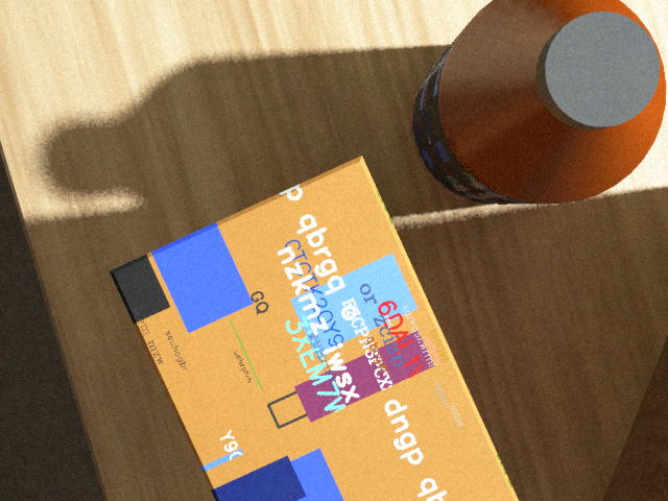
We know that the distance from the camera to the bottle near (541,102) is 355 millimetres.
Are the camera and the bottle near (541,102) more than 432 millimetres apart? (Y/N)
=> N
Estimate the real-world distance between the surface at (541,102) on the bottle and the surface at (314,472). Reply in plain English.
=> The direct distance between the surface at (541,102) on the bottle and the surface at (314,472) works out to 157 millimetres.
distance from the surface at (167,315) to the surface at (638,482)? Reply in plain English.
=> The straight-line distance between the surface at (167,315) and the surface at (638,482) is 334 millimetres.
